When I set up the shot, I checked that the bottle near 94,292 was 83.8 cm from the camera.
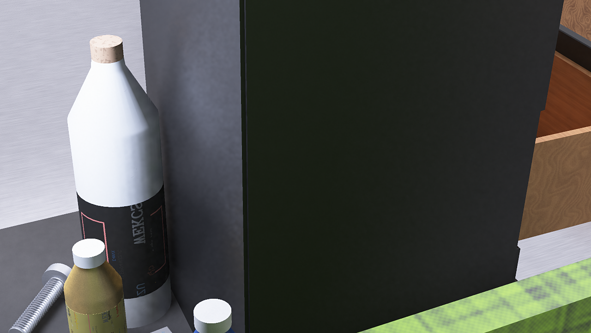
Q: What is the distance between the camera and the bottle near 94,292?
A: It's 83.8 cm away.
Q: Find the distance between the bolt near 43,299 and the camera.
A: That's 95 cm.
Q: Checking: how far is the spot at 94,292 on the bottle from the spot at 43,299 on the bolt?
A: It comes to 13.8 cm.
